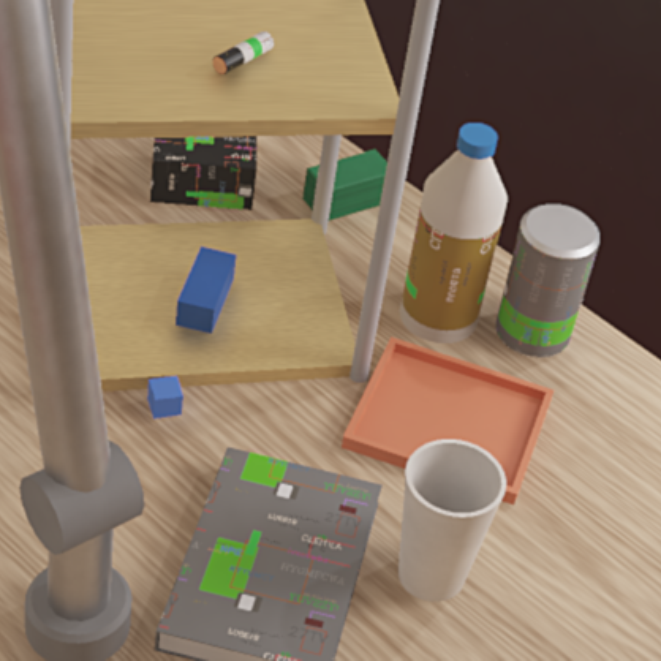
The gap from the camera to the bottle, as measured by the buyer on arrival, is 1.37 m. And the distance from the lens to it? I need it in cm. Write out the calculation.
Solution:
Depth ≈ 137.0 cm (as stated)
No estimate is needed, so the answer is 137.0 cm.
